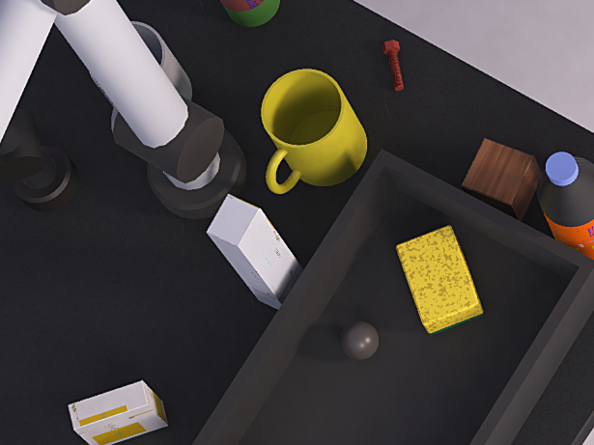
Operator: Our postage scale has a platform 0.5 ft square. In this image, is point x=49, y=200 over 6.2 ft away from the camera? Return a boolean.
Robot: true
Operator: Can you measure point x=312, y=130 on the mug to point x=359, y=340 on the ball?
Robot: around 0.9 ft
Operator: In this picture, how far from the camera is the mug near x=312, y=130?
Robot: around 10 ft
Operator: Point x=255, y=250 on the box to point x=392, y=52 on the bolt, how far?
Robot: around 1.1 ft
